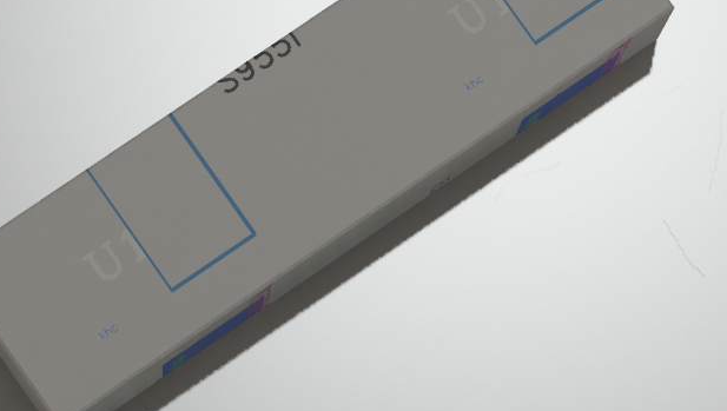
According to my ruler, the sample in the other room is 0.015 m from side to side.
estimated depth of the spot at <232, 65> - 1.047 m
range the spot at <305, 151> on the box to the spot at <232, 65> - 0.05 m
